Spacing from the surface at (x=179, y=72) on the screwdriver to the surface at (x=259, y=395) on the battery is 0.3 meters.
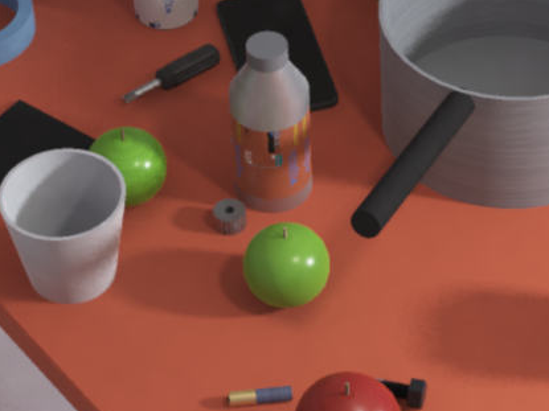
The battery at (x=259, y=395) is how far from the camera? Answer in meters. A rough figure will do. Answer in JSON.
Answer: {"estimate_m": 1.4}
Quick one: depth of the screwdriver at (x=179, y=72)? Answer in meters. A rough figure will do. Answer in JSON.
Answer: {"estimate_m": 1.6}
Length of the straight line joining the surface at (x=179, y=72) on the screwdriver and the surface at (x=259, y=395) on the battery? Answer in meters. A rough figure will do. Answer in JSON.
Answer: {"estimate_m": 0.3}
